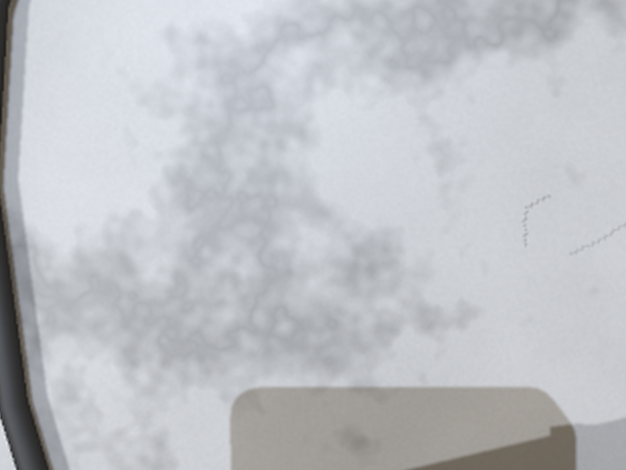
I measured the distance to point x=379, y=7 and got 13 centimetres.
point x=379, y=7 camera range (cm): 13
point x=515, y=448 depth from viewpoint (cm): 12.9
